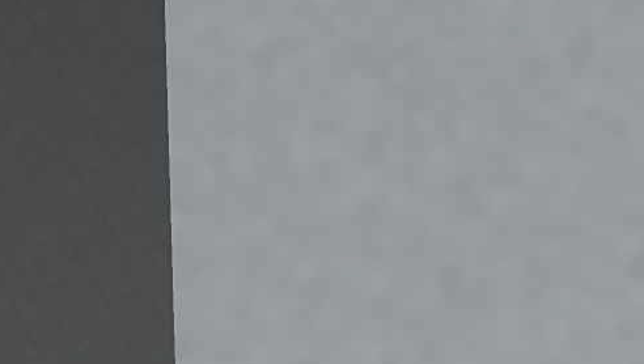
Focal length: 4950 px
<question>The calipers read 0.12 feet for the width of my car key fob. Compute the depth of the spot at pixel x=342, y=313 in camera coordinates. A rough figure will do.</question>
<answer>Roughly 6 feet</answer>
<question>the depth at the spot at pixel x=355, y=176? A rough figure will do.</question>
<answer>Roughly 6 feet</answer>
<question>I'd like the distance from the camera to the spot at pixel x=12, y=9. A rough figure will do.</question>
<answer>Roughly 15 feet</answer>
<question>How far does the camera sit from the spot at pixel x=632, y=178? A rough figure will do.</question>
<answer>Roughly 6 feet</answer>
